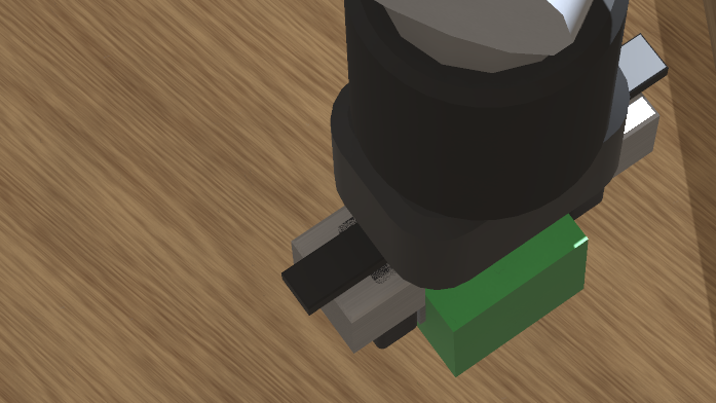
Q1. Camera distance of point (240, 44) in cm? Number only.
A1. 195.4

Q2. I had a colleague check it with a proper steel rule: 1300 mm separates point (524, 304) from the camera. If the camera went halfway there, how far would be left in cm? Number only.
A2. 65

